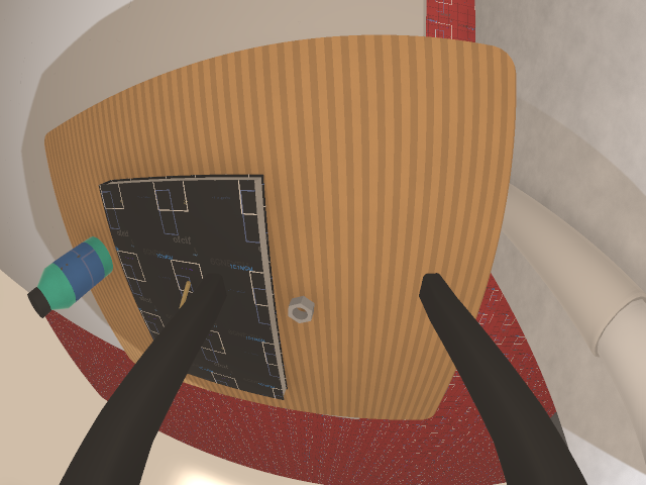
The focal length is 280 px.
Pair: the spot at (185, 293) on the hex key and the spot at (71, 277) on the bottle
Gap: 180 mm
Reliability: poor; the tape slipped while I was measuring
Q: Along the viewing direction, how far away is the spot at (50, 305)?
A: 174 mm
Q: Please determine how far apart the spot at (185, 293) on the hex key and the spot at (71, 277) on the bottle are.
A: 139 mm
